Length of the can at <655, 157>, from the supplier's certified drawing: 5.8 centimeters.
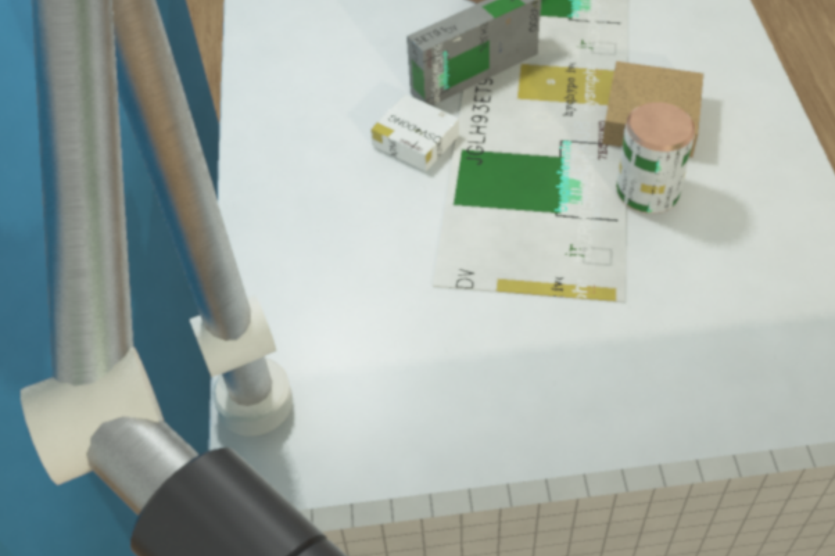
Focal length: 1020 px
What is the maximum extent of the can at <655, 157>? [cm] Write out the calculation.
Actual span = 5.8 cm (from the question)
So the length is 5.8 cm.
